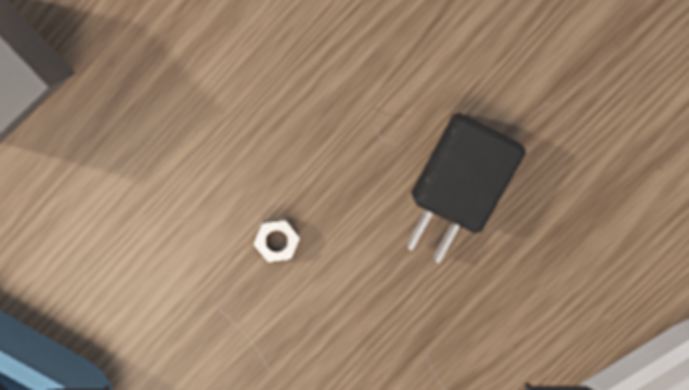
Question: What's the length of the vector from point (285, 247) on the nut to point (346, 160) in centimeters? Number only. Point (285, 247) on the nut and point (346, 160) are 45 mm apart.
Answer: 4.5

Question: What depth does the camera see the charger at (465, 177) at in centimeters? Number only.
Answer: 37

